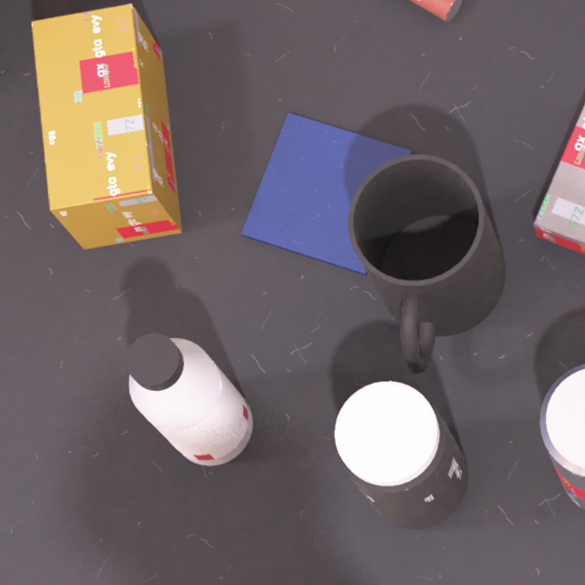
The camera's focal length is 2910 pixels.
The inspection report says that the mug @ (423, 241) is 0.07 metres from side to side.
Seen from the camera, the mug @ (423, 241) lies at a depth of 1.64 metres.
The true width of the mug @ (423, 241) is 0.07 metres.
